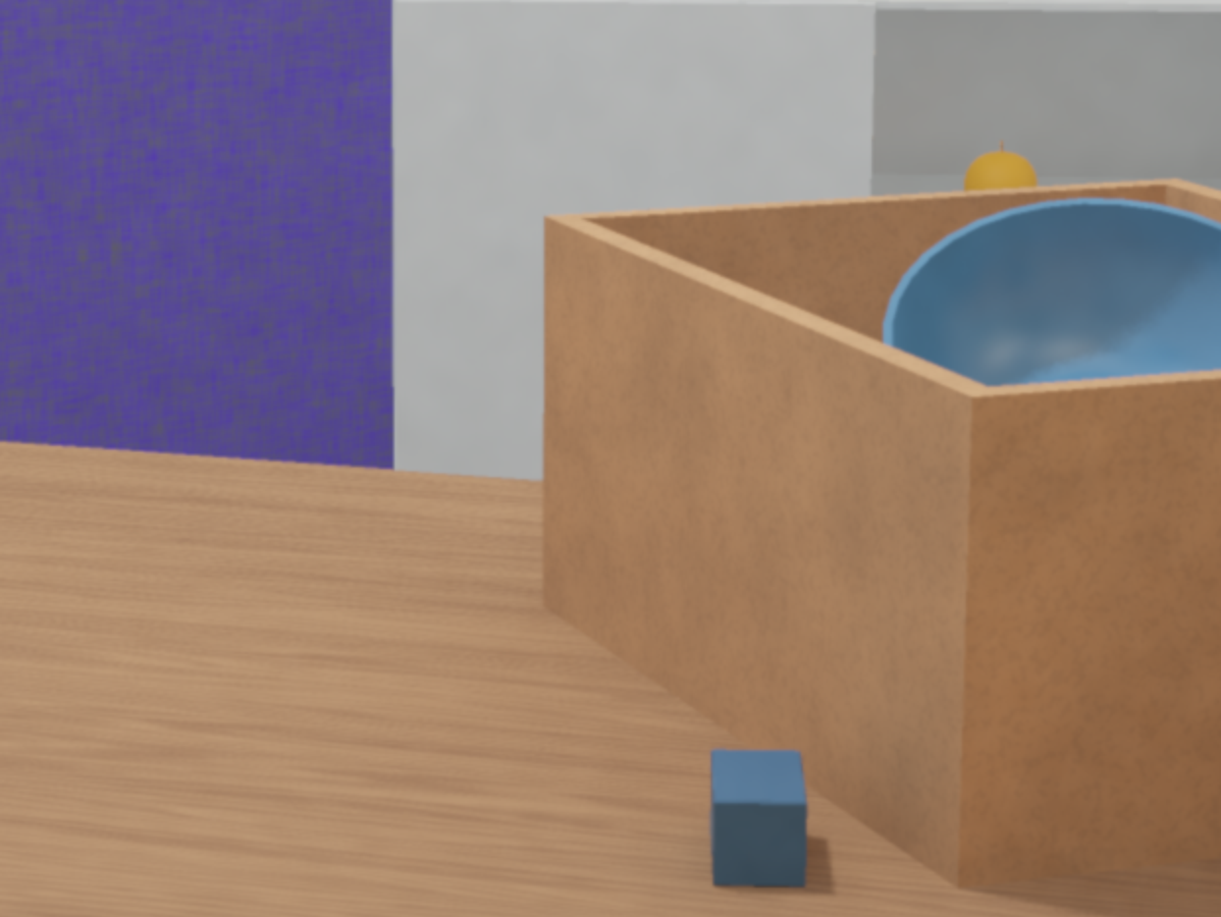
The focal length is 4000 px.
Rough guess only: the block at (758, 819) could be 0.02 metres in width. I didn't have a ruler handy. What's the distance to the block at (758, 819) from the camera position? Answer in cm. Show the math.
True size ≈ 3.2 cm
Opposite edges: (711, 818), (805, 818)
Apparent size = 805 − 711 = 94 px
Depth = focal length × true size ÷ apparent size = 4000 × 3.2 ÷ 94 = 136.2 cm
